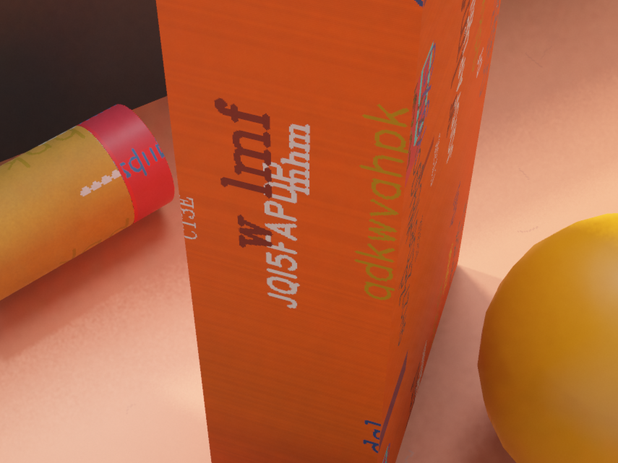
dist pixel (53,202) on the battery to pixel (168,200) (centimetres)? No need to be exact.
4

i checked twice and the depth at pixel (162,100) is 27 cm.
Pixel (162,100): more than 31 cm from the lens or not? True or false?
False.

